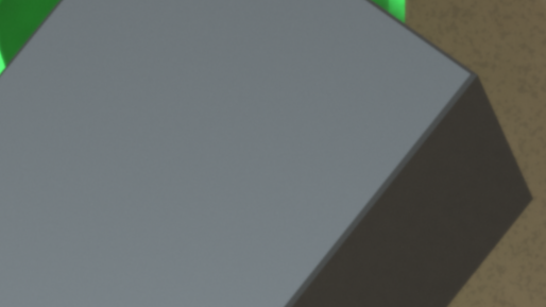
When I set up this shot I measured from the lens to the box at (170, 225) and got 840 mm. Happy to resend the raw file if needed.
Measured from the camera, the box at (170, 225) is 840 mm away.
